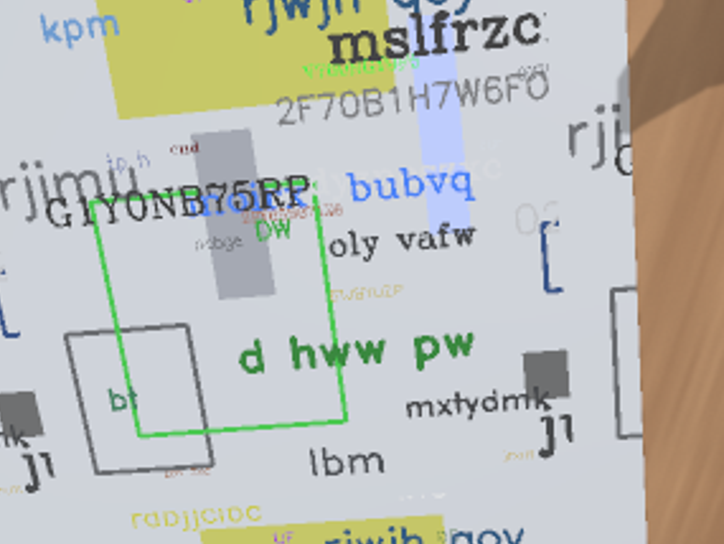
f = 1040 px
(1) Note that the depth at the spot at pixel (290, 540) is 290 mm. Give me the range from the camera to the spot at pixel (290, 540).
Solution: 290 mm
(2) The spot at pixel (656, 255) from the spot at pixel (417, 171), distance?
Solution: about 64 mm
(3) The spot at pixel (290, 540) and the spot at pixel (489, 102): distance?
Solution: about 132 mm
